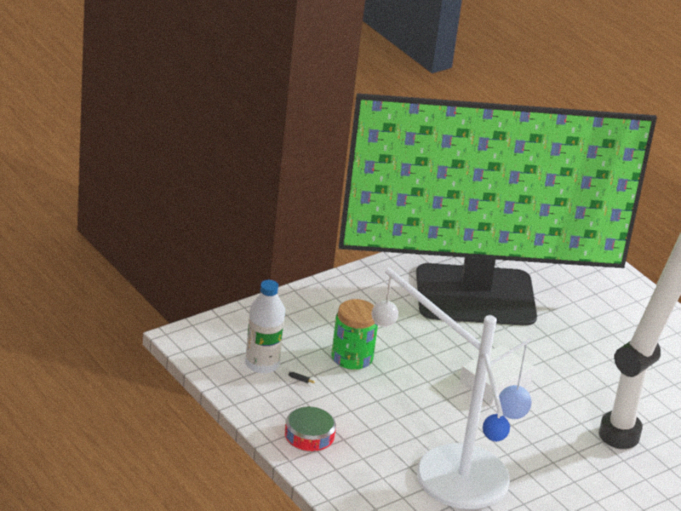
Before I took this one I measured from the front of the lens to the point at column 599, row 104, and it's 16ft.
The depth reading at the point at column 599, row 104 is 16ft.
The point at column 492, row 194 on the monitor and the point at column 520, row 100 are 6ft apart.
